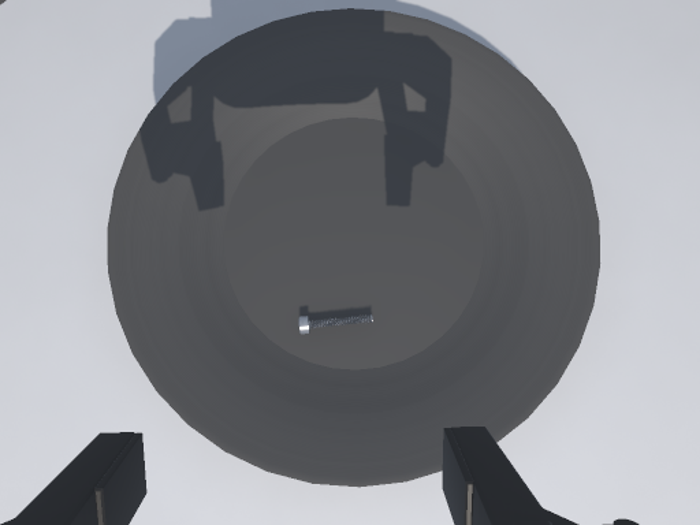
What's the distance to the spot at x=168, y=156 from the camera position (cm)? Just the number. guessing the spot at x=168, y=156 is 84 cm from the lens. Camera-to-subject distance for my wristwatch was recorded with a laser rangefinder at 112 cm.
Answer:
24.9
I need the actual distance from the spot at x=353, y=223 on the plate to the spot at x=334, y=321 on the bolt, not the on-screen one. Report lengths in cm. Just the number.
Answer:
4.7
